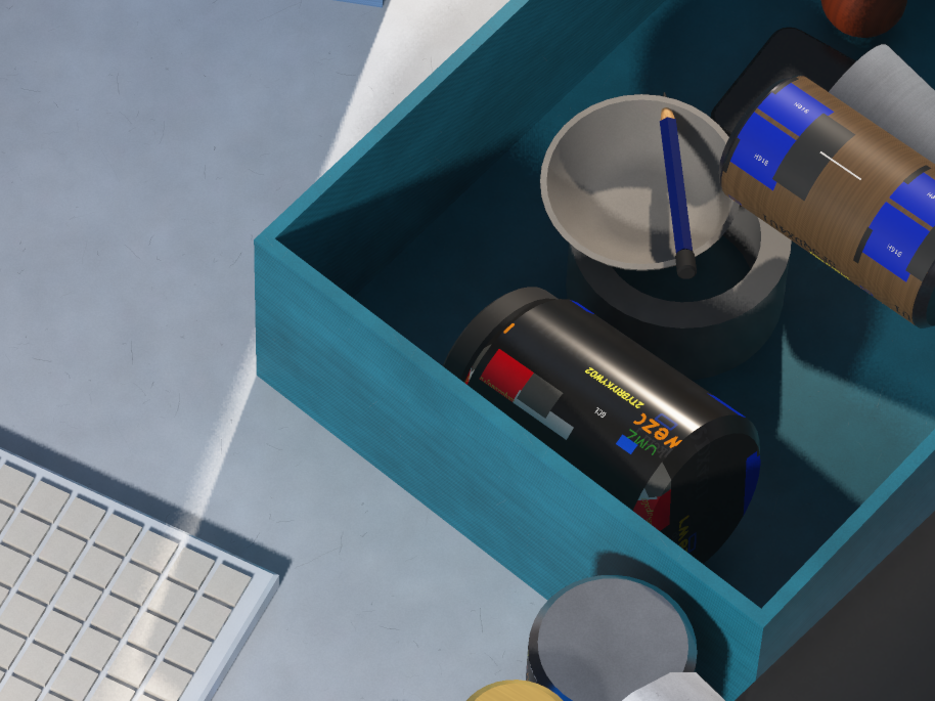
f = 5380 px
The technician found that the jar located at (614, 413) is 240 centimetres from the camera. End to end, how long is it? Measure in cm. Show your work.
Depth = 240.0 cm (your figure)
Opposite edges: (484, 308), (747, 508)
Size in the image = √((747 - 484)² + (508 - 308)²) = 330 px
Physical size = depth × size in the image / focal length = 240.0 × 330 / 5380 = 14.7 cm
